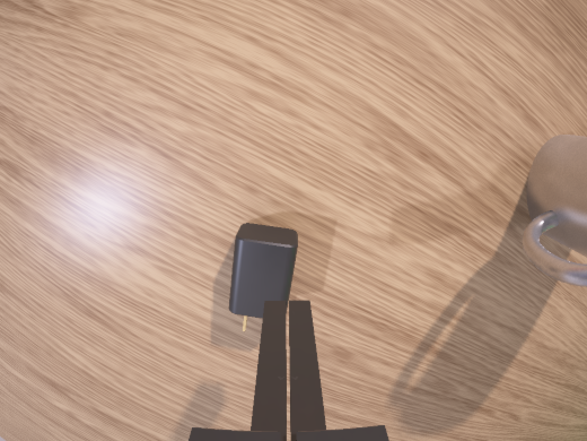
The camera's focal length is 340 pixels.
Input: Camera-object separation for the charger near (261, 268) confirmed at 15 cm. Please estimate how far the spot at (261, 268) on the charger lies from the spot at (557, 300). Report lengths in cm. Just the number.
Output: 21.4
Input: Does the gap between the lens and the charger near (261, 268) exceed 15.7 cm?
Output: No
